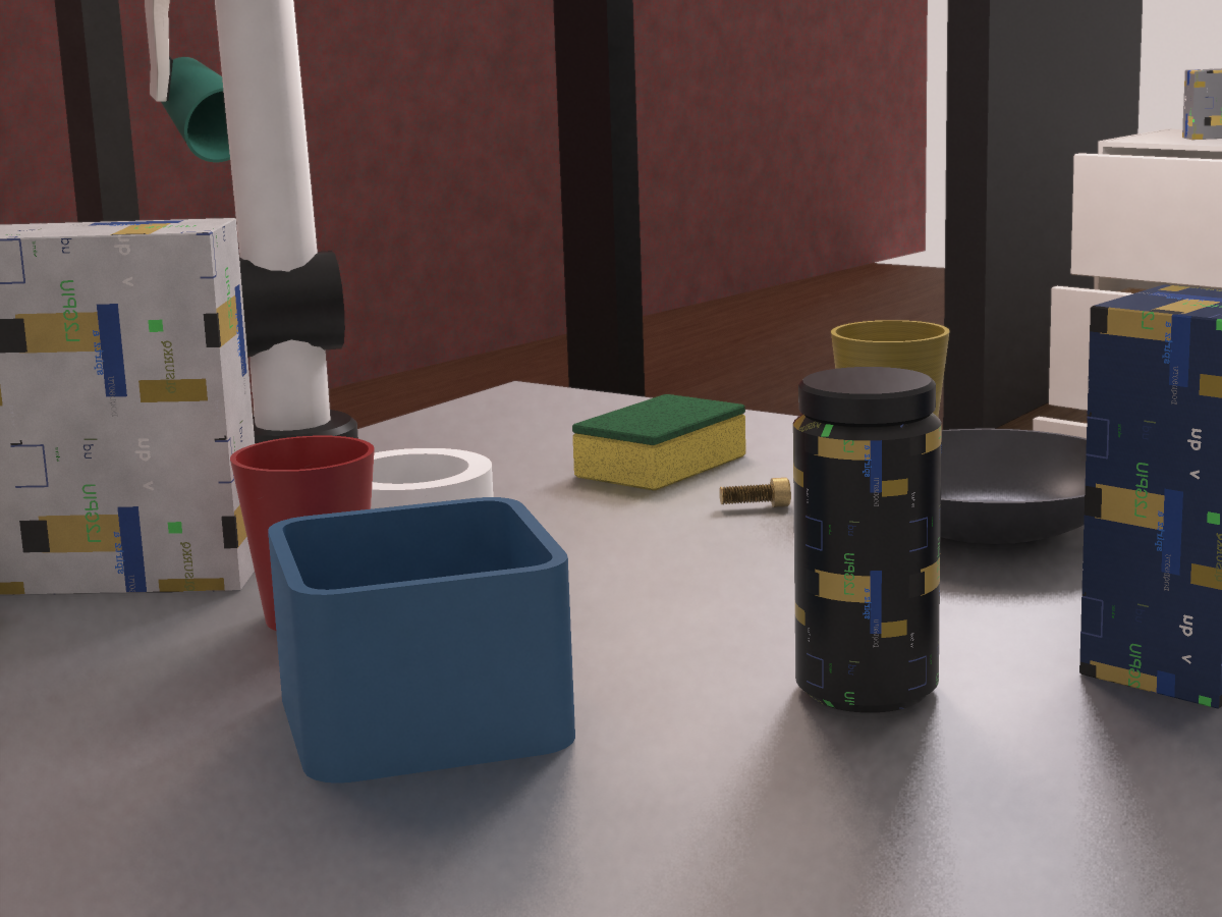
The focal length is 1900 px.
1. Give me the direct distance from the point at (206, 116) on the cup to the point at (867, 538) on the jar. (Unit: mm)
1136
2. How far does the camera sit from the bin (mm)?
811
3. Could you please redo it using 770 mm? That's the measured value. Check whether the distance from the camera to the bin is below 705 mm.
No
